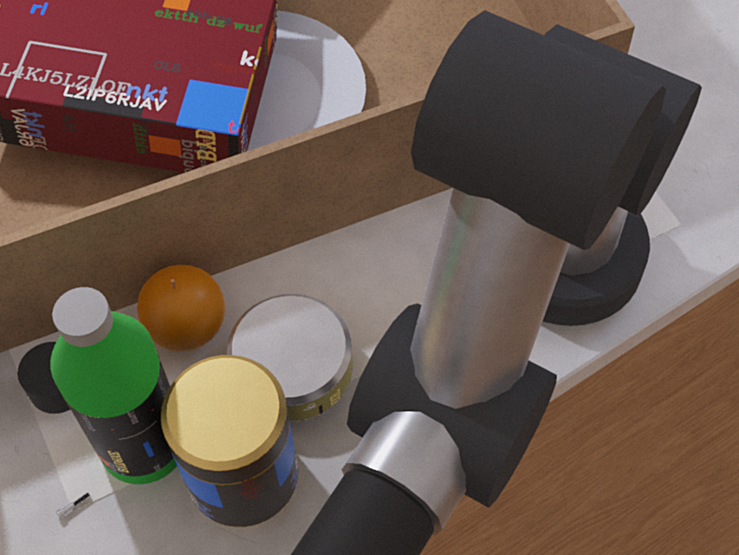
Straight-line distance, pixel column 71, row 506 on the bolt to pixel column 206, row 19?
37.4 centimetres

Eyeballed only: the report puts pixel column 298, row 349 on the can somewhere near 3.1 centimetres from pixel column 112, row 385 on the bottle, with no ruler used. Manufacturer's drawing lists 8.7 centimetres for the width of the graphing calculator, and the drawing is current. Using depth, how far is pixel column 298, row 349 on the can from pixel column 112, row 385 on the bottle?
16 centimetres

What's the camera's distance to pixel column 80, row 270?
78.6 centimetres

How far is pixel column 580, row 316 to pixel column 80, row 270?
34.6 centimetres

